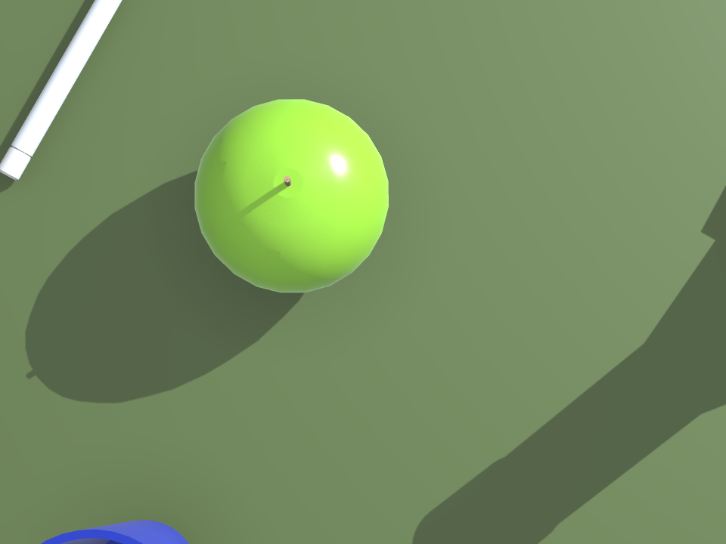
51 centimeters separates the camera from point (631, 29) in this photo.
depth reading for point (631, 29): 51 centimeters
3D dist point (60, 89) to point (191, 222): 7.4 centimeters
